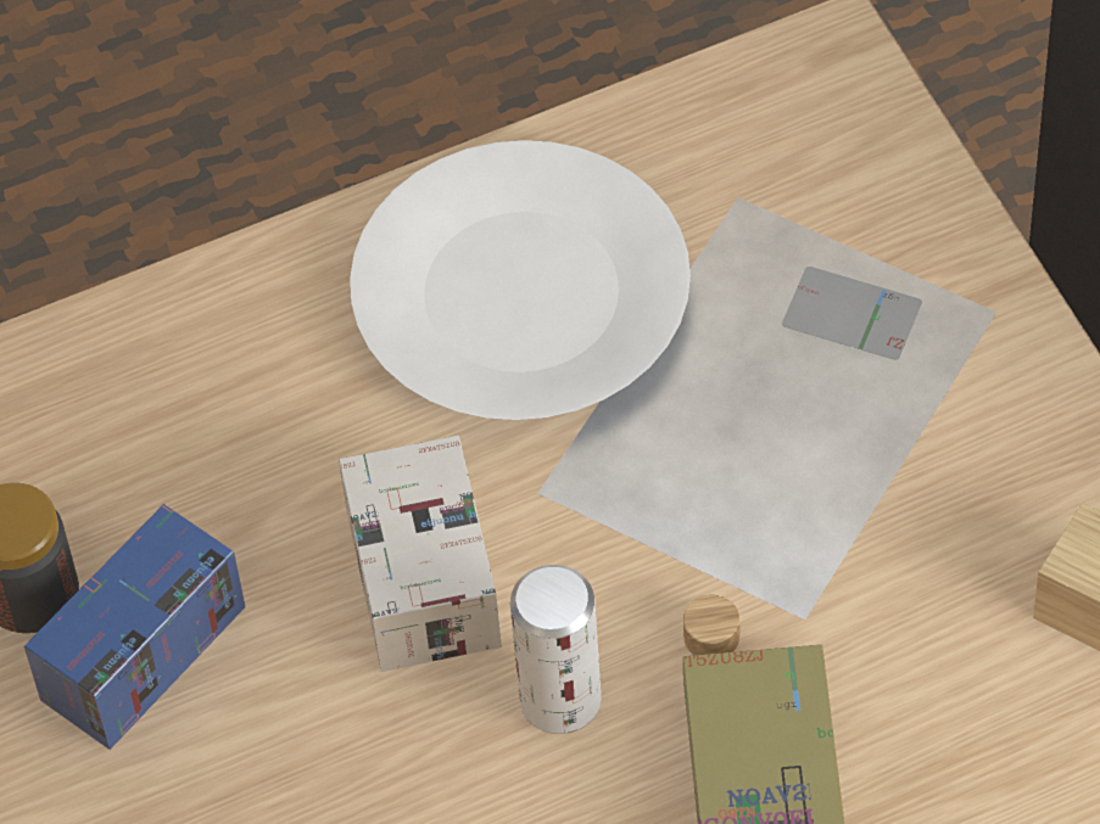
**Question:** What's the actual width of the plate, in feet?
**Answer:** 0.8 ft

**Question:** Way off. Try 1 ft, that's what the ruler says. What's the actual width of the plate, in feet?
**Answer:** 1 ft

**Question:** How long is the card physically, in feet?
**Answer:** 0.4 ft

